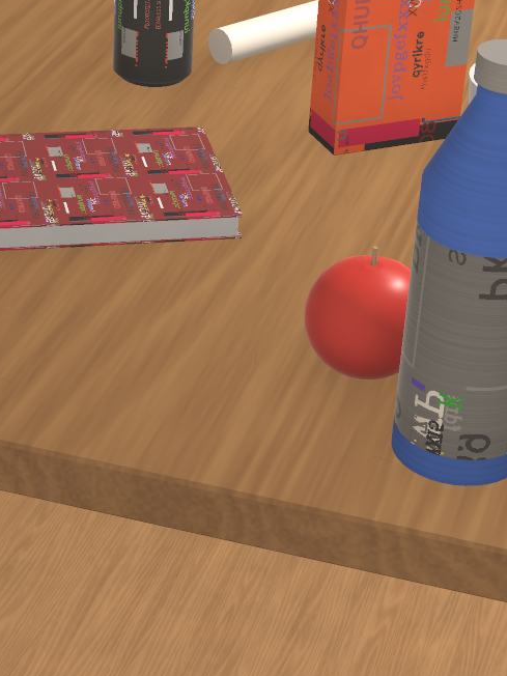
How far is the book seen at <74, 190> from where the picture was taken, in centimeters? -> Estimated at 111.7 cm.
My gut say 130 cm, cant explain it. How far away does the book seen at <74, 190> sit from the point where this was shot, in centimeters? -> About 111.7 cm.
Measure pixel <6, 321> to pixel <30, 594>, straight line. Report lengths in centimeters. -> It comes to 92.2 cm.
